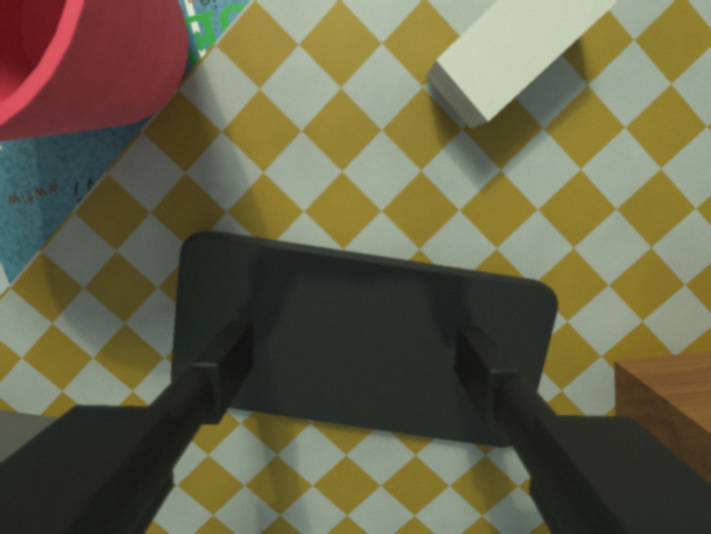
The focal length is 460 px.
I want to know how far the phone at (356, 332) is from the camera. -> 18.2 cm
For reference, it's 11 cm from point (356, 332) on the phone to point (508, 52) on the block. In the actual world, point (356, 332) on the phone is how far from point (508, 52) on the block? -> 11 cm
